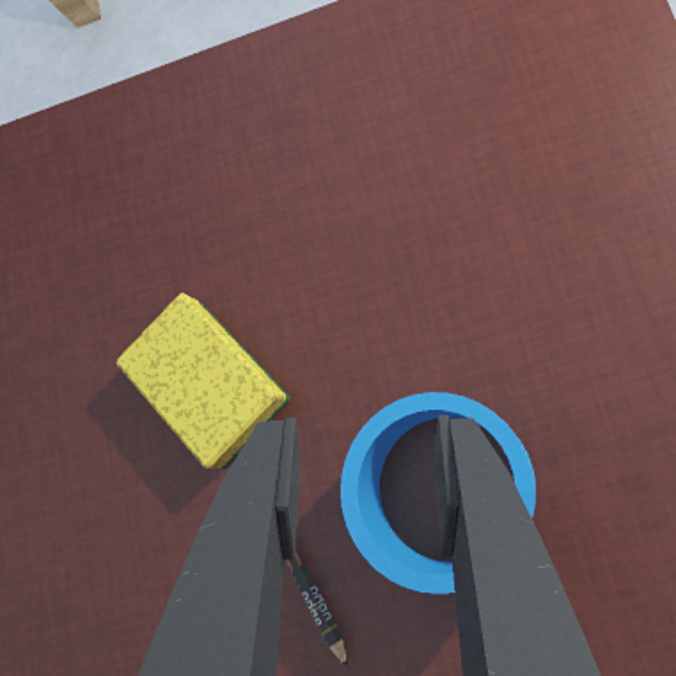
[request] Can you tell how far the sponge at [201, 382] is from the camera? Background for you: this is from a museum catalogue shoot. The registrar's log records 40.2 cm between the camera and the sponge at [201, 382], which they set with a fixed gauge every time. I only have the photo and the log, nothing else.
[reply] 40.2 cm.
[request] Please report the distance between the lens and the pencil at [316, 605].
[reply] 37.8 cm.
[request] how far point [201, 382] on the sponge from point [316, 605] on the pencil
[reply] 13.3 cm.
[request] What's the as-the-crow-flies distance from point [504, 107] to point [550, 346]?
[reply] 14.3 cm.
